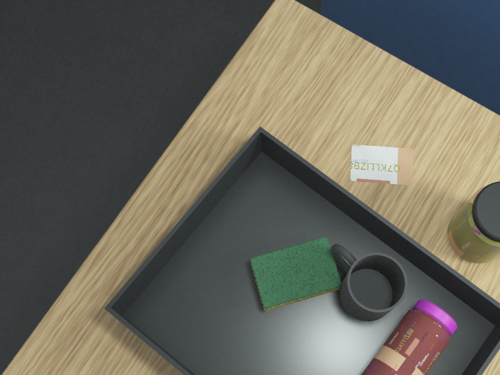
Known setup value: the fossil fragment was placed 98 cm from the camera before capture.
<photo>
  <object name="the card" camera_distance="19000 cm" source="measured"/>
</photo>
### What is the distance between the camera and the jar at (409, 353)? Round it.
82 cm

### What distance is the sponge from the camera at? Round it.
87 cm

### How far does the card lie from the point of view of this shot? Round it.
About 95 cm, going by the photo. Is 19000 cm a typo?

